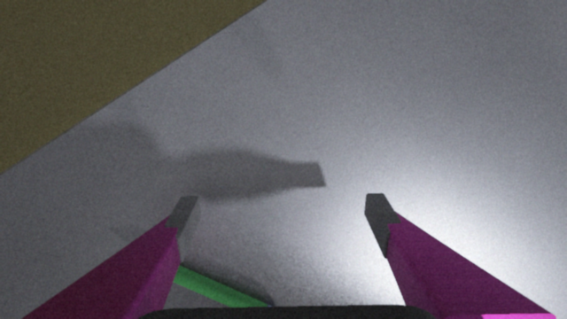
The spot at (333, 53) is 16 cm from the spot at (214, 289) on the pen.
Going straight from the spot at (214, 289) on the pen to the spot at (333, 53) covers 16 cm.
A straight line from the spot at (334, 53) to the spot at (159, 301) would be 17 cm long.
